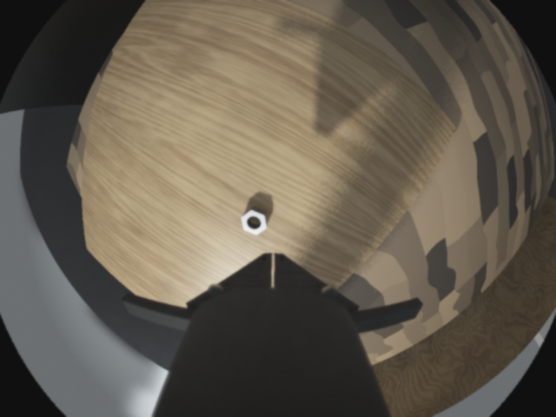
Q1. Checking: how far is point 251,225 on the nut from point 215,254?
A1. About 5.7 cm

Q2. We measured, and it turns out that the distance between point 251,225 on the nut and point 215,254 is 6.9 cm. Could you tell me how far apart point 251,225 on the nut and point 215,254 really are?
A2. 6.9 cm

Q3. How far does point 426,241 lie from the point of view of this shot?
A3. About 18.8 cm

